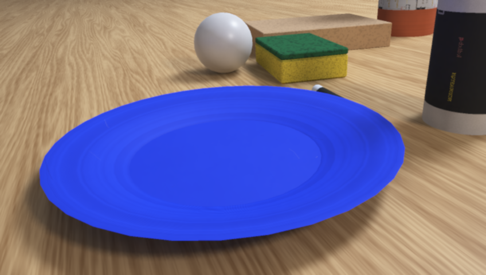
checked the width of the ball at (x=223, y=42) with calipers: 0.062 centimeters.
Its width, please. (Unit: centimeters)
That 0.062 centimeters doesn't fit this picture. I'd estimate 6.4 centimeters.
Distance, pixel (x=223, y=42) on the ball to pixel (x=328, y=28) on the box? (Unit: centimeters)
17.6 centimeters.
